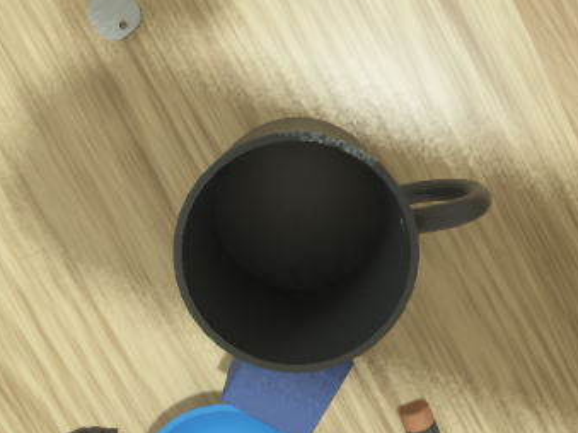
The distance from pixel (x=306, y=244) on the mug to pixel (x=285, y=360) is 10.2 cm.
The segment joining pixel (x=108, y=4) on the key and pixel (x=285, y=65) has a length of 8.6 cm.
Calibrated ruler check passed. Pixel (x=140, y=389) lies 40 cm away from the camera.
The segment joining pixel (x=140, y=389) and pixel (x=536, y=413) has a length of 20.1 cm.
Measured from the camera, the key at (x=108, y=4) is 36.4 cm away.
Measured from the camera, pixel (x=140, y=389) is 40 cm away.
